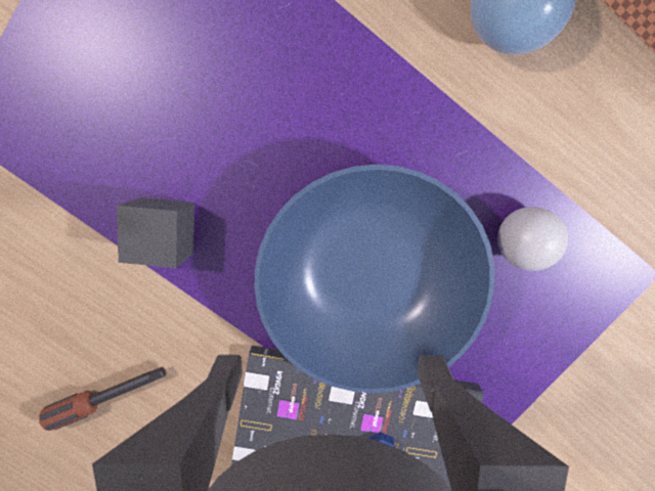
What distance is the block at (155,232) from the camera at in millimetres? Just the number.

287

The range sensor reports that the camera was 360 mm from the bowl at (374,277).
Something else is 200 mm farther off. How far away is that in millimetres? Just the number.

560

